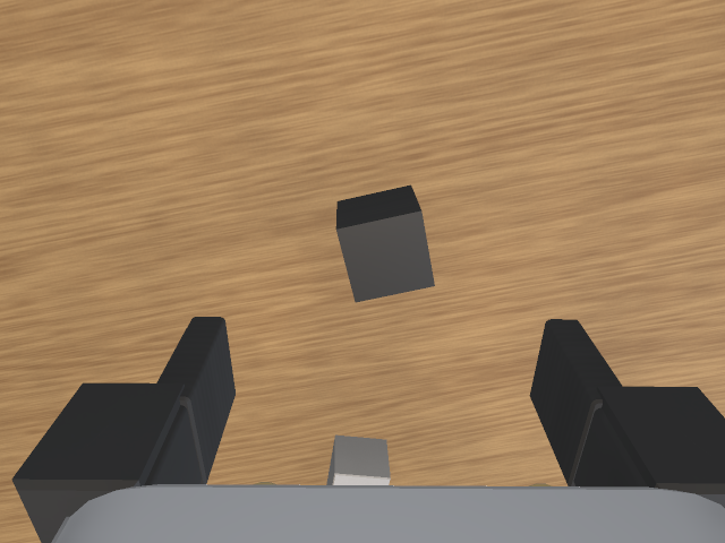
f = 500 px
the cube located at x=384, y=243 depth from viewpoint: 16.3 cm.
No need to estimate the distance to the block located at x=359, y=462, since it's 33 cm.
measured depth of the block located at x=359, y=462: 33 cm.
